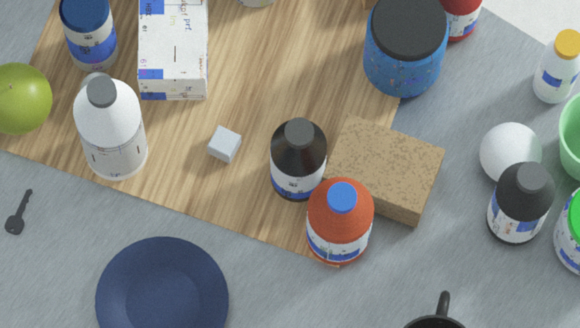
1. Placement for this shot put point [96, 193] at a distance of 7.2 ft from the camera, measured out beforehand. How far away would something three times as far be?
21.6 ft
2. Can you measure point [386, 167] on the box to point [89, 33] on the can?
1.1 ft
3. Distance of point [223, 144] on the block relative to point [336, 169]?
0.4 ft
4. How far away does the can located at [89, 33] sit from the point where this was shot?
6.9 ft
